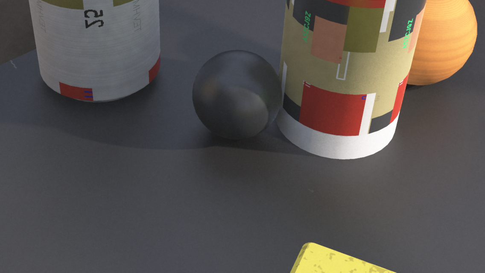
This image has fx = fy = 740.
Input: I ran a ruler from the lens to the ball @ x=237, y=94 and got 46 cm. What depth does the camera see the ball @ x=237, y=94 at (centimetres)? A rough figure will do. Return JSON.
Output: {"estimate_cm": 46}
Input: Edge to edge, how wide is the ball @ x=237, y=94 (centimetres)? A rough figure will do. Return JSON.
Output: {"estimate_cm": 6}
